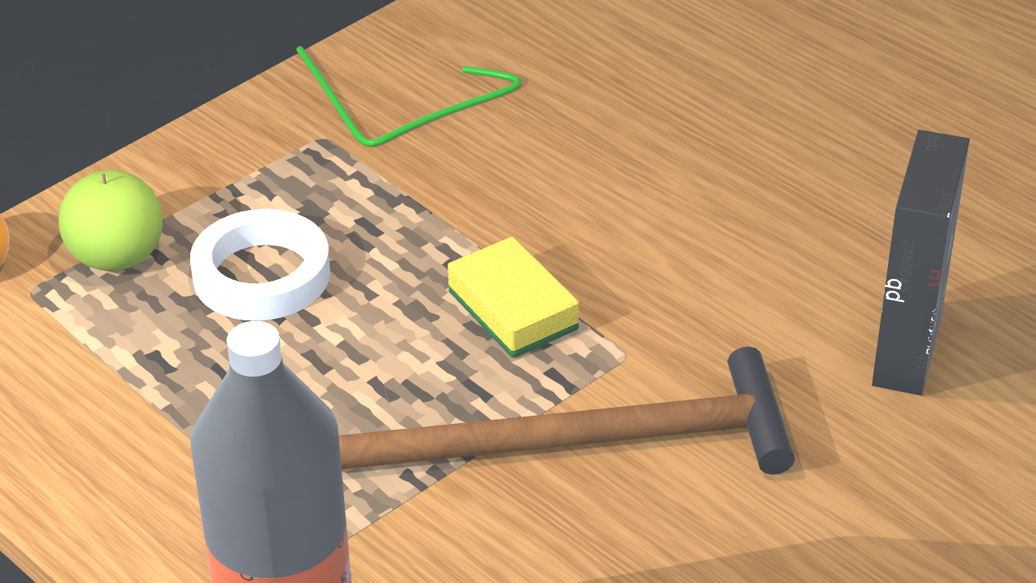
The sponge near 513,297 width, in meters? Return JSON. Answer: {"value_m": 0.07}
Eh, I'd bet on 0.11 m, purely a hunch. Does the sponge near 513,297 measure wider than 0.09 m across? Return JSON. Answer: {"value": false}
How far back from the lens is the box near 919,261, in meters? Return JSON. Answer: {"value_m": 1.58}
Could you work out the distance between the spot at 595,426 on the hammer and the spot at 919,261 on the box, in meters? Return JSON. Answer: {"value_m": 0.26}
